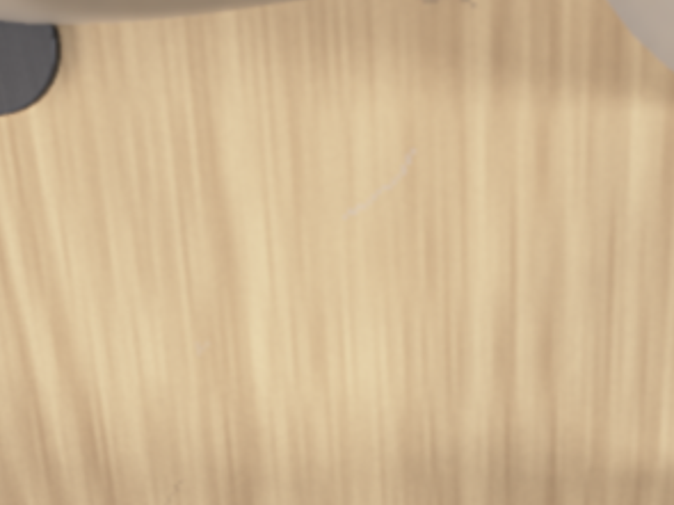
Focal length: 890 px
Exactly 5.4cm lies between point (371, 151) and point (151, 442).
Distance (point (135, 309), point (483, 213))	5cm
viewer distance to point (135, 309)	13cm
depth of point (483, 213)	11.6cm
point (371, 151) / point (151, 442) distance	5.4cm
